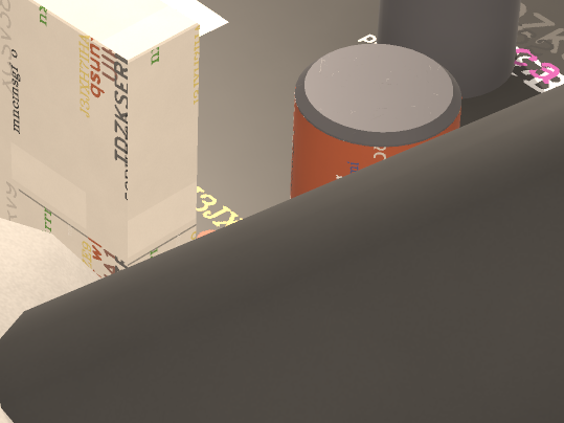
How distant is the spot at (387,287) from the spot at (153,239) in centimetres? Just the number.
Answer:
72.2
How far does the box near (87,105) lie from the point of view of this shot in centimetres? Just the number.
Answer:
122.6
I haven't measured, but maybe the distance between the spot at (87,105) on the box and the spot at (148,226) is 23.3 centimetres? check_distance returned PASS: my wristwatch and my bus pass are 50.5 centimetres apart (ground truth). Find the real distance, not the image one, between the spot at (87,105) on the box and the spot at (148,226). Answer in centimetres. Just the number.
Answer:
6.3
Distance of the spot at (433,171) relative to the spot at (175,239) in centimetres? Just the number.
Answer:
72.2
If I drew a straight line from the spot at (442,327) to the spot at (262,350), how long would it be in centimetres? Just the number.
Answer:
3.4
